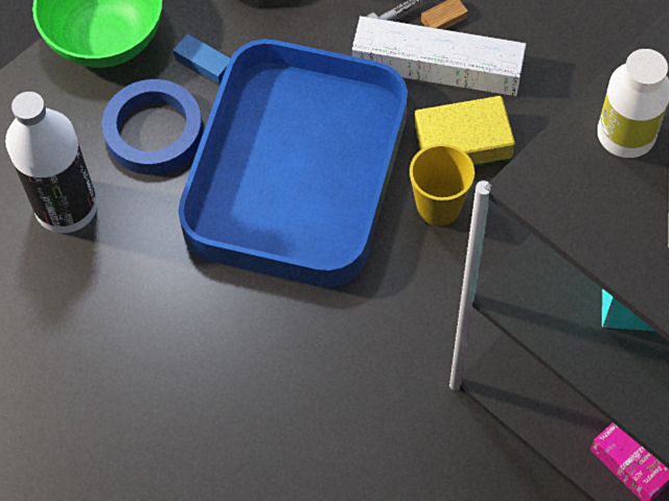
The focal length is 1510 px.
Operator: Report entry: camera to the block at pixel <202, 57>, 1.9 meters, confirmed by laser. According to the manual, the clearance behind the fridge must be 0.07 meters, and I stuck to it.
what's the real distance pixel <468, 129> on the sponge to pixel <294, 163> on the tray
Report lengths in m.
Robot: 0.22 meters
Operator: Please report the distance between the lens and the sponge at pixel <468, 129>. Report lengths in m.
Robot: 1.82 meters
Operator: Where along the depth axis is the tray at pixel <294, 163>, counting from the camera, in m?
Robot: 1.85 meters
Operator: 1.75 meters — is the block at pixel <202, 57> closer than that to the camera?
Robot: no
